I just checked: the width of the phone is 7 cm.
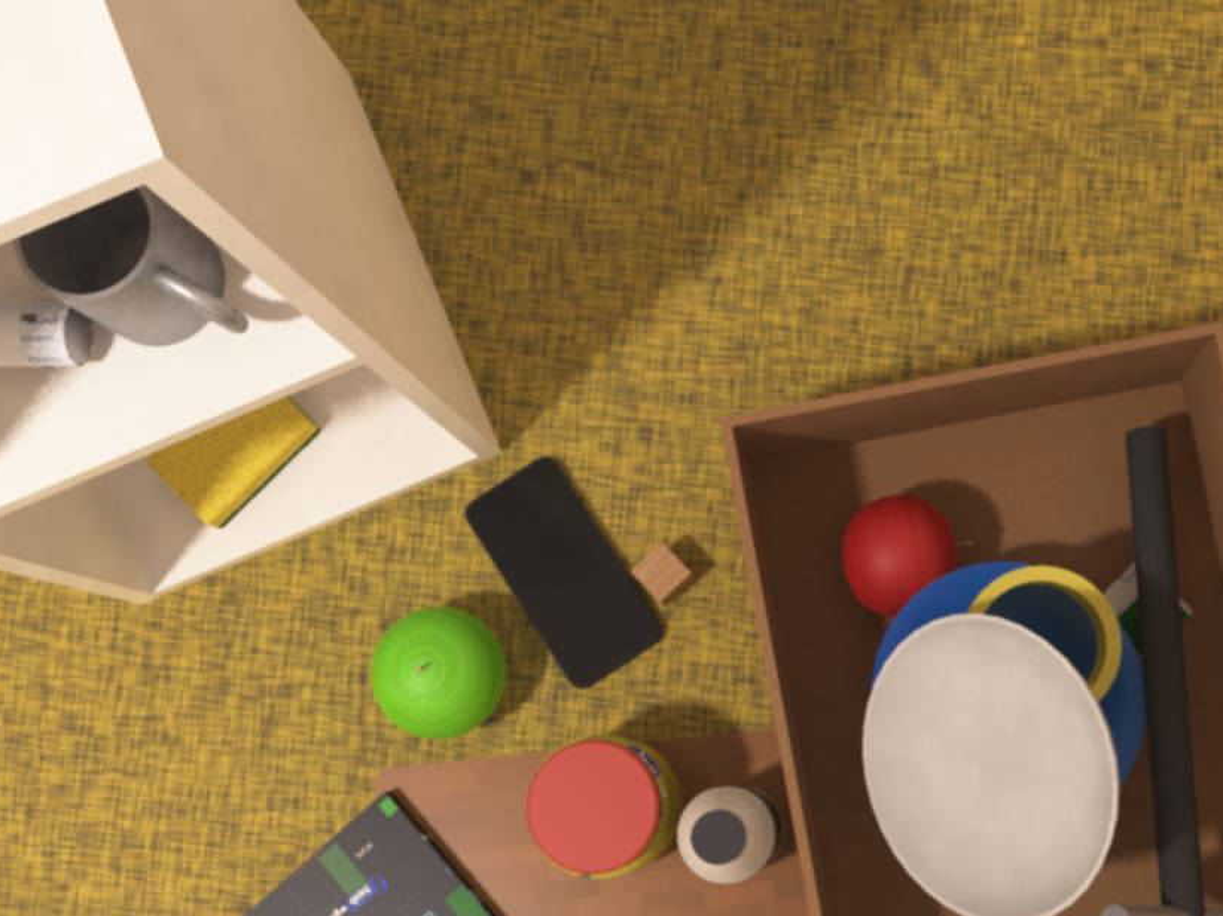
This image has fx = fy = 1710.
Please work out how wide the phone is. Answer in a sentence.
The span of the phone from edge to edge is 7 cm.
